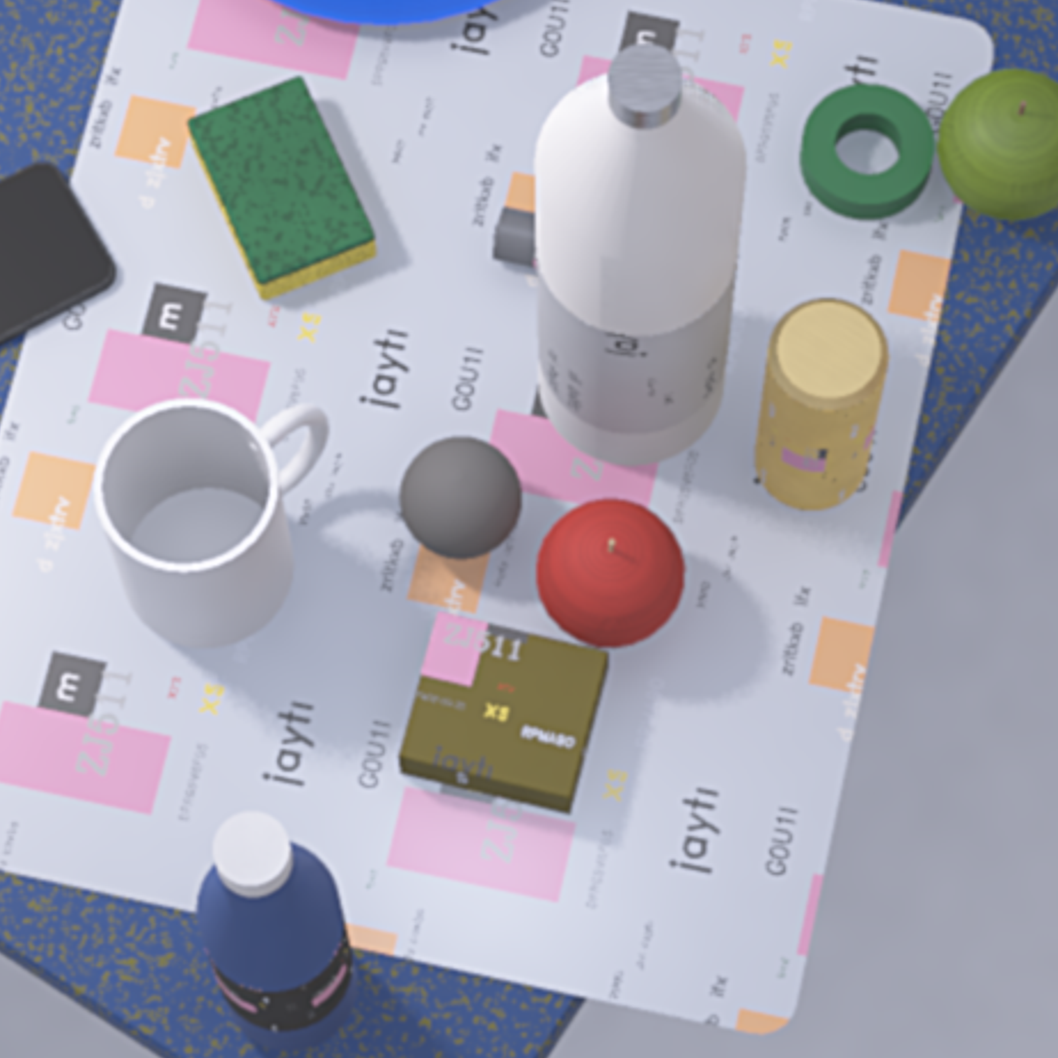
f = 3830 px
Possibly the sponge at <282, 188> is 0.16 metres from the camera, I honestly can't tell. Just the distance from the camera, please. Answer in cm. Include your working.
Physical size: about 6.1 cm
Endpoints: (222, 214), (339, 162)
Size in the image = sqrt((339 - 222)^2 + (214 - 162)^2) = 128 px
Distance = focal length * physical size / size in the image = 3830 * 6.1 / 128 = 182.5 cm
